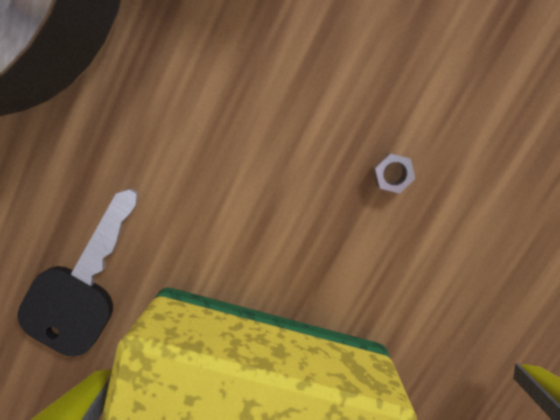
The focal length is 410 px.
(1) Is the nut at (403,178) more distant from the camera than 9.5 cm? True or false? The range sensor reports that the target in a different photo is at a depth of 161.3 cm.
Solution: true
